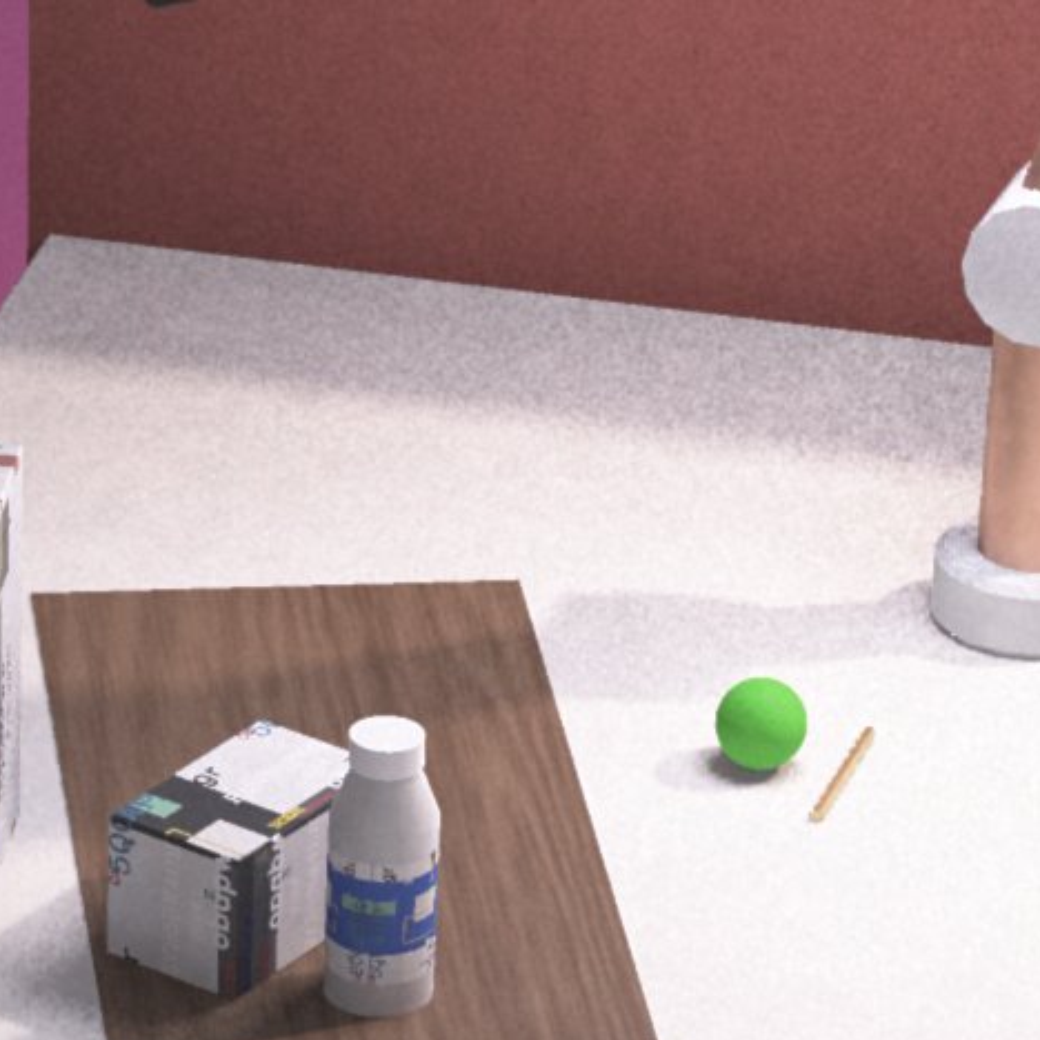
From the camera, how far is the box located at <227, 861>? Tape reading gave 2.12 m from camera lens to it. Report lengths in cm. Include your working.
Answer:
Depth = 212.0 cm, as given
Answer: 212.0 cm
